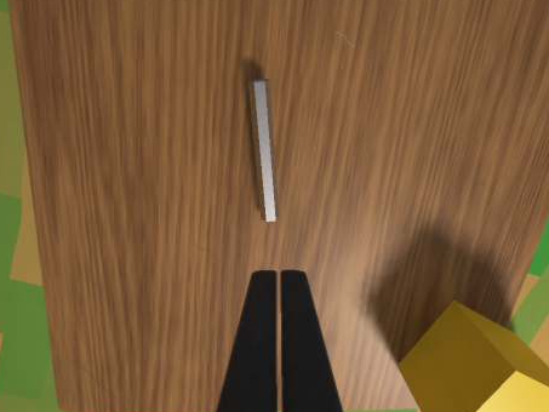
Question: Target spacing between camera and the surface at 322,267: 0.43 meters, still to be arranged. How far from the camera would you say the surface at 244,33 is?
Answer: 0.148 meters

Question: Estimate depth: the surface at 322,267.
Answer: 0.191 meters

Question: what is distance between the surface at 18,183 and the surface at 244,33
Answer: 0.107 meters

